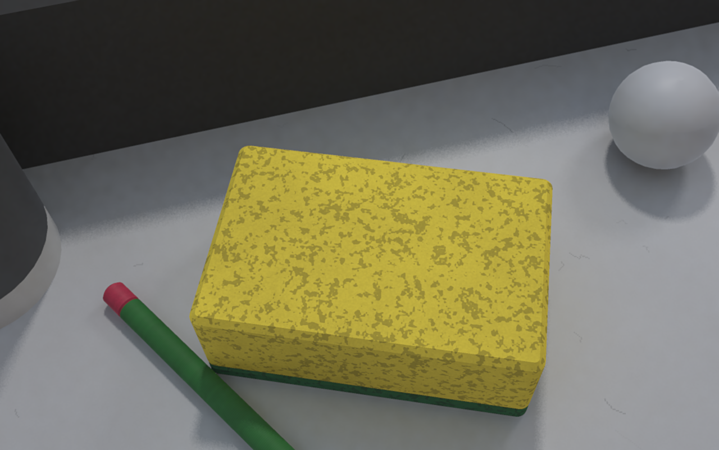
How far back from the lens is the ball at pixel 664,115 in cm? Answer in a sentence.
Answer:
The scene depth at the ball at pixel 664,115 is 28.5 centimeters.
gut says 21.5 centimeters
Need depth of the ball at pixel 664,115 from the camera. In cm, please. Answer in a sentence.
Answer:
Seen from the camera, the ball at pixel 664,115 lies at a depth of 28.5 centimeters.
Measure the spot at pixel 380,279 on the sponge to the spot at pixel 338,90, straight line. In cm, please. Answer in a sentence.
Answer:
Between the spot at pixel 380,279 on the sponge and the spot at pixel 338,90, the distance is 11.2 centimeters.
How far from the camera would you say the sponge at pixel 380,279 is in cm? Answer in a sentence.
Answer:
The scene depth at the sponge at pixel 380,279 is 24.6 centimeters.
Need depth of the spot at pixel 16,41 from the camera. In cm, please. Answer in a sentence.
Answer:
Seen from the camera, the spot at pixel 16,41 lies at a depth of 27.2 centimeters.
